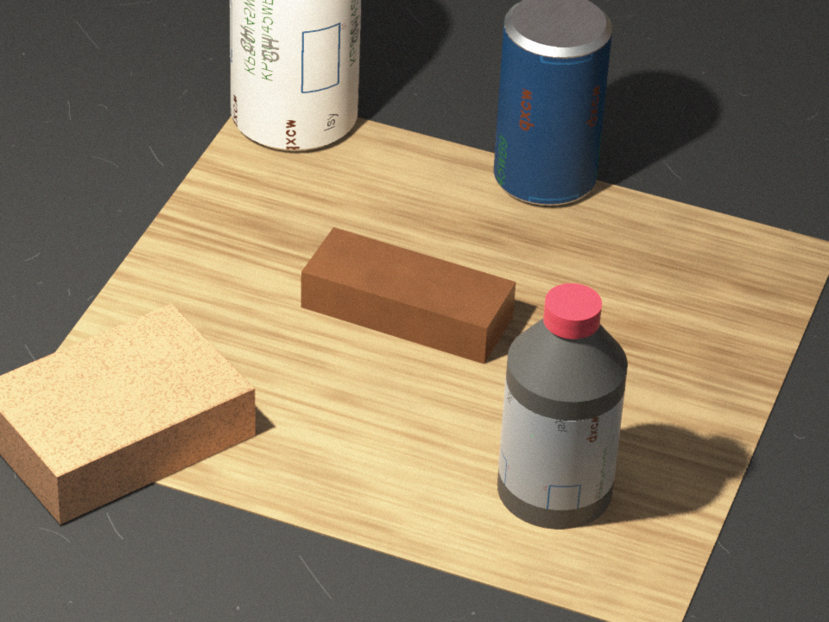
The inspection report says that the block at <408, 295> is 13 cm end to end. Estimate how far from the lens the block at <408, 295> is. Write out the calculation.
Actual span = 13.0 cm (given)
Opposite edges: (307, 263), (508, 325)
Span in pixels = √((508 − 307)² + (325 − 263)²) = 210 px
Focal length ≈ 2690 px
Depth = focal length × actual span ÷ span in pixels = 2690 × 13.0 ÷ 210 = 166.5 cm
